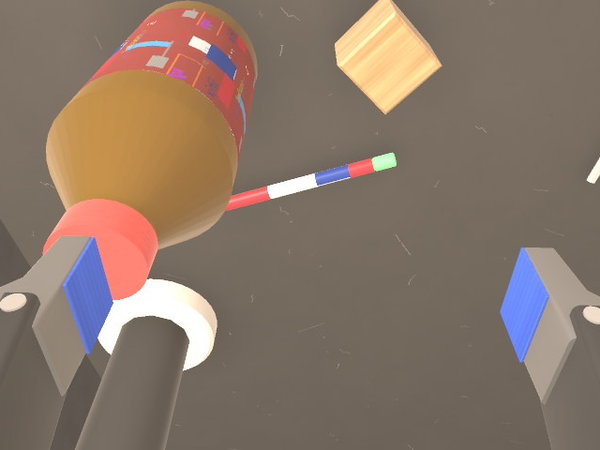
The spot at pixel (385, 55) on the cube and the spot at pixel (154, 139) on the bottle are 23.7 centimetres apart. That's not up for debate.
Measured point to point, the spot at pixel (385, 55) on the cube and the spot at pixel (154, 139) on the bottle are 23.7 centimetres apart.
